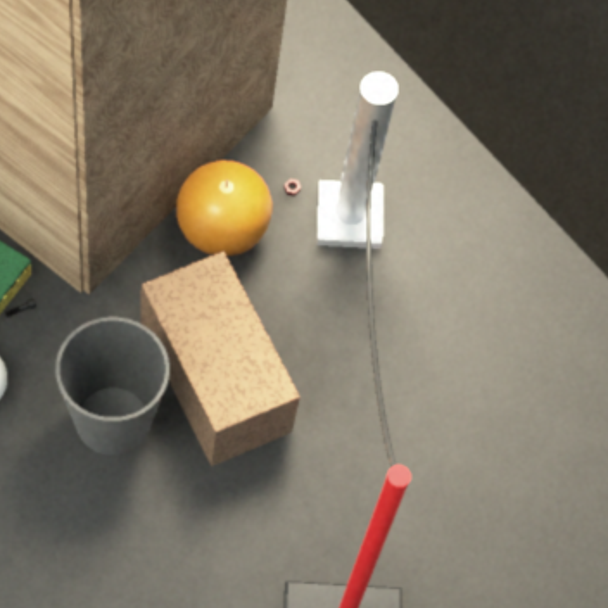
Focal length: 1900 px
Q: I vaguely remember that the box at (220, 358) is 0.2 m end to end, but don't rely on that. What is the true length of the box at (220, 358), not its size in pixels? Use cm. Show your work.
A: Depth ≈ 159.3 cm
Edges: (175, 271), (262, 444)
Apparent size = sqrt((262 - 175)^2 + (444 - 271)^2) = 194 px
Actual size = depth * apparent size / focal length = 159.3 * 194 / 1900 = 16.3 cm
